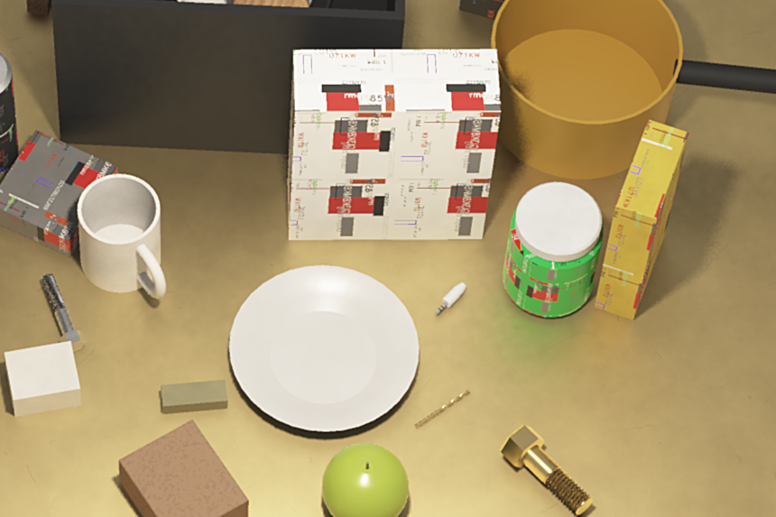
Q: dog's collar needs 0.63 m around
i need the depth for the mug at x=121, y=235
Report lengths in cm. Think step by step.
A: True size ≈ 10.4 cm
Endpoints: (115, 174), (124, 291)
Size in pixels = √((124 - 115)² + (291 - 174)²) = 117 px
Focal length ≈ 3230 px
Depth = focal length · true size / size in pixels = 3230 · 10.4 / 117 = 287.1 cm
